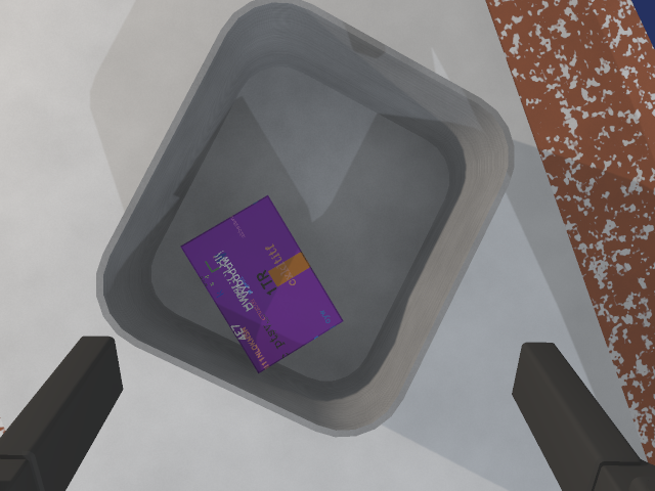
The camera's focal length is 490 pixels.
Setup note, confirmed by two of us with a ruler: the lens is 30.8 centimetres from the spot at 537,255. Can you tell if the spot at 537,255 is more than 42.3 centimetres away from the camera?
No.
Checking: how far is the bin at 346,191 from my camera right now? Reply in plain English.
29.3 centimetres from the camera.
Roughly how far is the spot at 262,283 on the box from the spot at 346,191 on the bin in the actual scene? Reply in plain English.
It comes to 8.6 centimetres.
